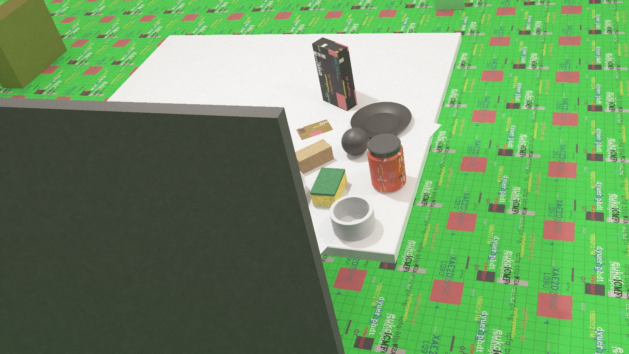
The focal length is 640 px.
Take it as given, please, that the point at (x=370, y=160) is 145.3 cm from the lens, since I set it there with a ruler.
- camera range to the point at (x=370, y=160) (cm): 145.3
